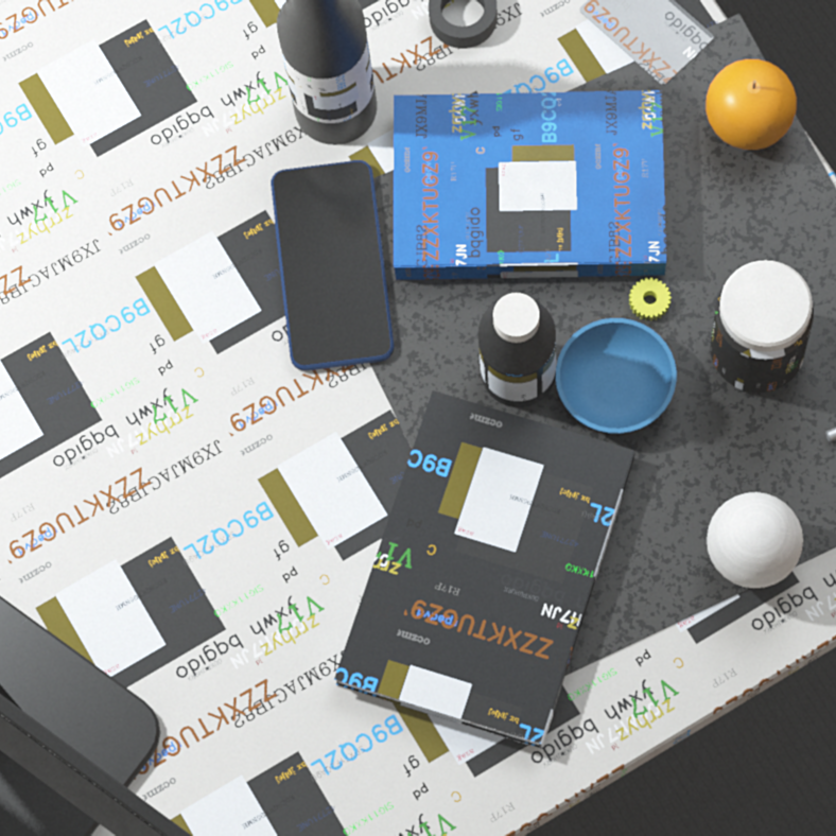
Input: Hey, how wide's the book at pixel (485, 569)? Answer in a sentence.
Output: That'd be about 0.15 metres.
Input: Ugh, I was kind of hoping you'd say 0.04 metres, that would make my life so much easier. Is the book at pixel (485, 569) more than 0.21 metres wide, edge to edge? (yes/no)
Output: no
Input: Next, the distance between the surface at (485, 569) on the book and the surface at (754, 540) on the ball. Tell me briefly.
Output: Somewhere around 0.19 metres.
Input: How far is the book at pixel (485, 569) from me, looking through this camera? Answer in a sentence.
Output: It's roughly 1.97 metres from the lens.
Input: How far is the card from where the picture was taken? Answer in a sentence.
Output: That's 2.11 metres.
